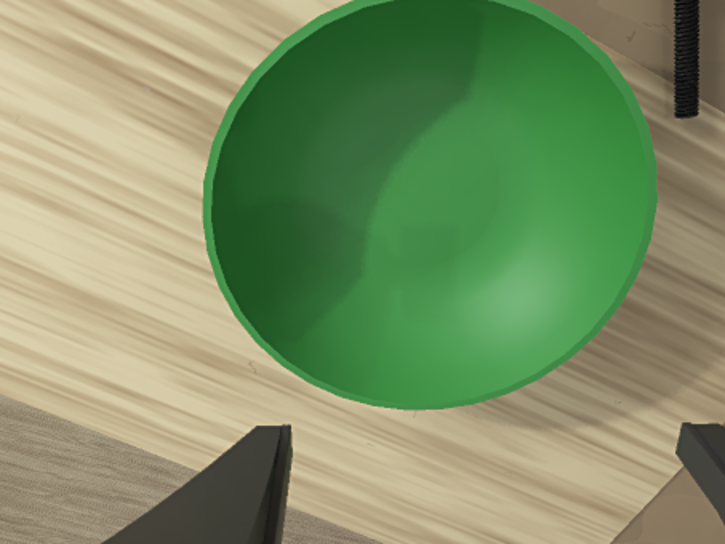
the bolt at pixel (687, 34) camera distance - 8.6 inches.
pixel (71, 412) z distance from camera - 11.6 inches.
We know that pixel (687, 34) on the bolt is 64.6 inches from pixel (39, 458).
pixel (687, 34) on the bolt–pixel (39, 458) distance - 64.6 inches.
